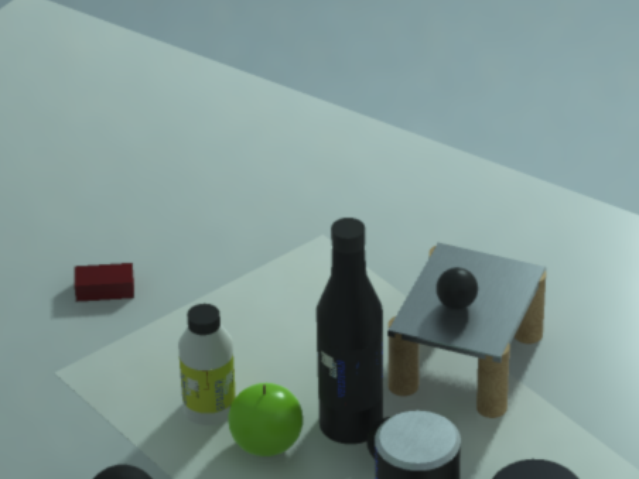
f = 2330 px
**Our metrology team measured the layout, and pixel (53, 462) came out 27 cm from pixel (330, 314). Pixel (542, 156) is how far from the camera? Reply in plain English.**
Pixel (542, 156) has a depth from the camera of 344 cm.

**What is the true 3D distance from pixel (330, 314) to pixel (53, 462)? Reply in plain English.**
Pixel (330, 314) and pixel (53, 462) are 27 cm apart.

